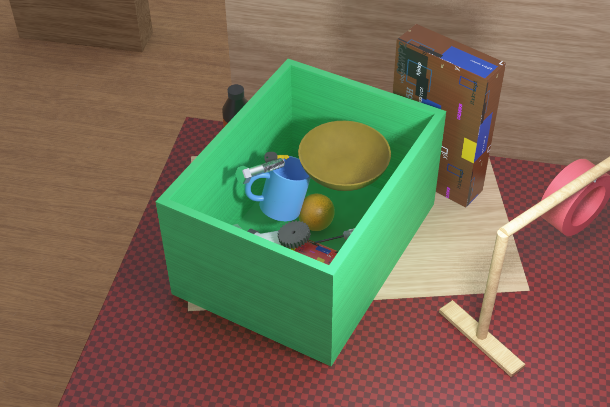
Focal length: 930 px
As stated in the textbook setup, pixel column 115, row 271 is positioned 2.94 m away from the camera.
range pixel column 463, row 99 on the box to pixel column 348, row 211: 0.34 m
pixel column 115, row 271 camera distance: 2.94 m
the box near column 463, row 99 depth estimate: 1.78 m
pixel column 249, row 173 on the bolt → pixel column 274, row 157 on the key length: 0.1 m
